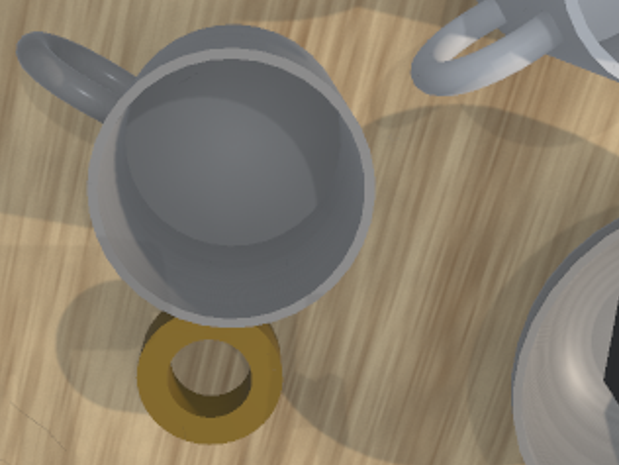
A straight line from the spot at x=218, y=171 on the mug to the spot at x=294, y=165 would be 2.8 cm long.
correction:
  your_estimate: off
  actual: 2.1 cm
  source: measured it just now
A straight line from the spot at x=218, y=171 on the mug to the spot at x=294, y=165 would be 2.1 cm long.
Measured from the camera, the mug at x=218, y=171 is 27.3 cm away.
